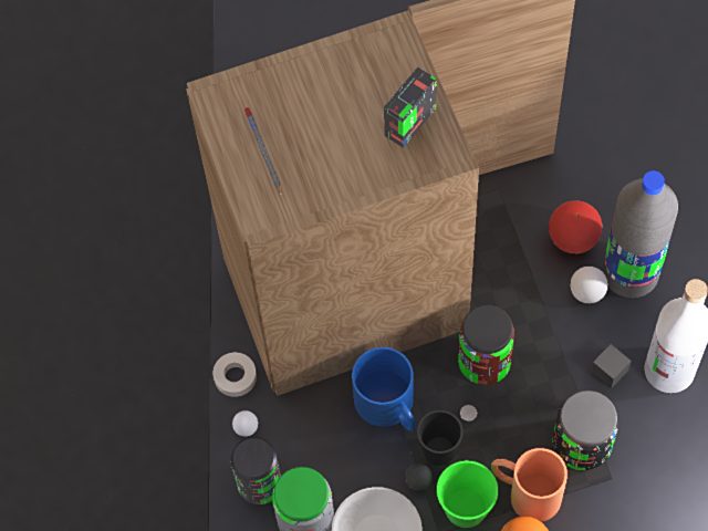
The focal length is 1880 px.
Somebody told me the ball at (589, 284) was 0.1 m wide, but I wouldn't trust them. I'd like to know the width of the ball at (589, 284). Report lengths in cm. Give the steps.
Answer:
Depth ≈ 285.8 cm
Edges: (571, 284), (606, 284)
Size in the image = 606 - 571 = 35 px
Actual size = depth * size in the image / focal length = 285.8 * 35 / 1880 = 5.3 cm
